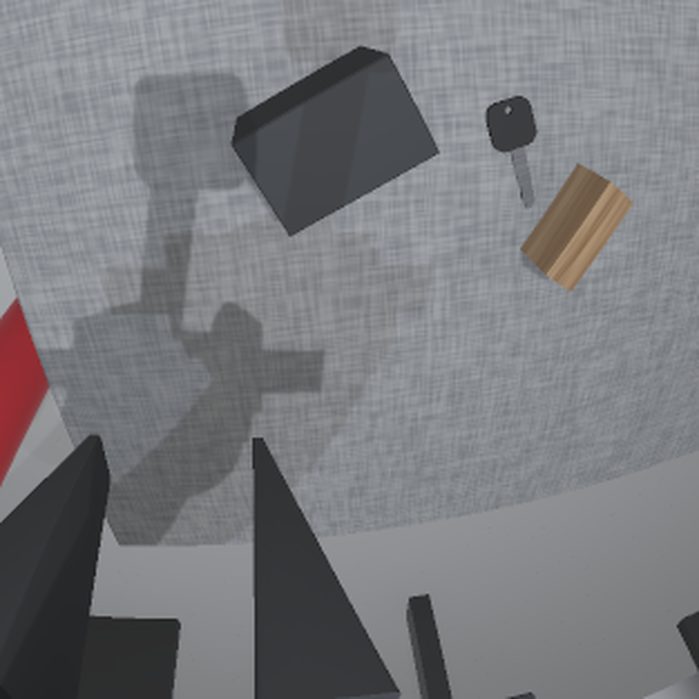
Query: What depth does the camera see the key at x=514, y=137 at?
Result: 24.9 centimetres
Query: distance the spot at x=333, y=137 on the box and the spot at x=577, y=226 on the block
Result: 13.6 centimetres
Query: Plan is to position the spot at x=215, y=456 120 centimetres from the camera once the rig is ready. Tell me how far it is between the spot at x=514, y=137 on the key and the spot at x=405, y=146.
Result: 9 centimetres
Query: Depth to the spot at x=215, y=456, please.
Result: 33.8 centimetres
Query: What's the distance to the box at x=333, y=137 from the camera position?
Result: 18.4 centimetres
